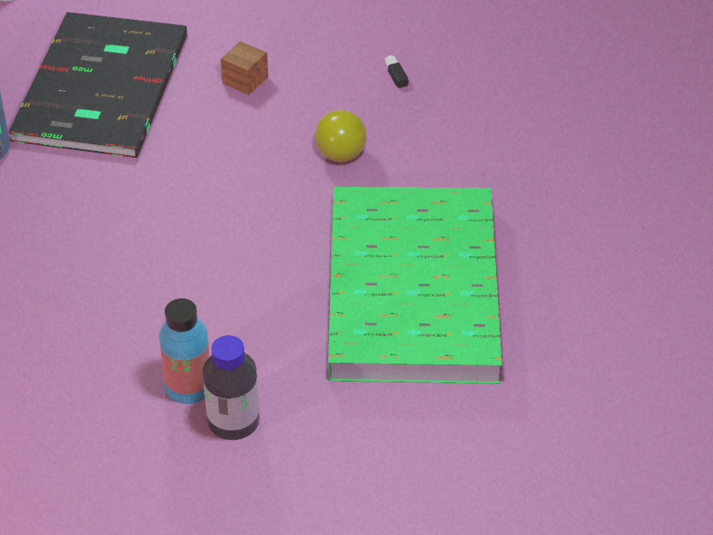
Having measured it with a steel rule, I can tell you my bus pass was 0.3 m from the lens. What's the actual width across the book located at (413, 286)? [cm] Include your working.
Distance ≈ 172.2 cm
Edges: (330, 284), (496, 286)
Apparent size = sqrt((496 - 330)^2 + (286 - 284)^2) = 166 px
Focal length ≈ 1730 px
Real size = distance * apparent size / focal length = 172.2 * 166 / 1730 = 16.5 cm
